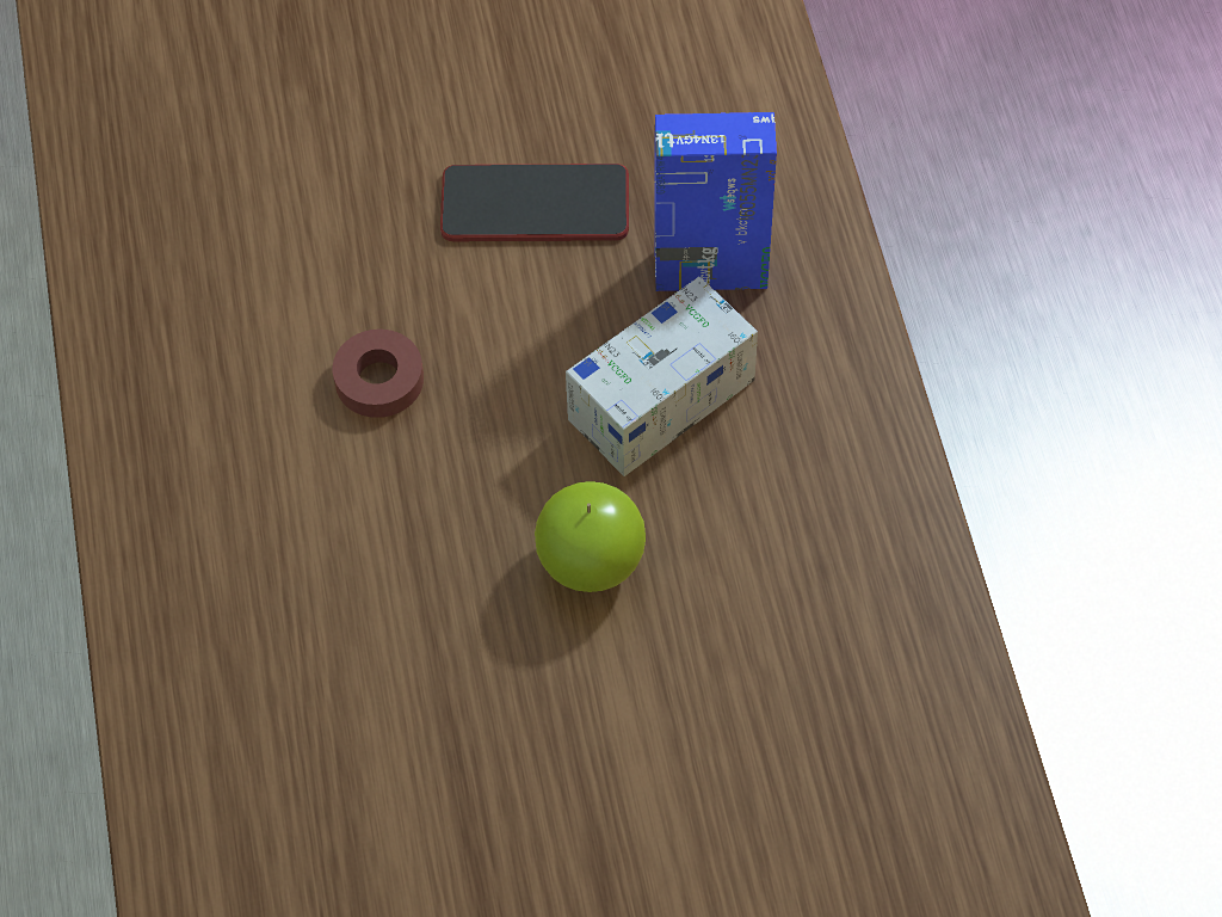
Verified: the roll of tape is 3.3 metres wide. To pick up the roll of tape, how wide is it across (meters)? That 3.3 metres doesn't fit this picture. I'd estimate 0.07 metres.
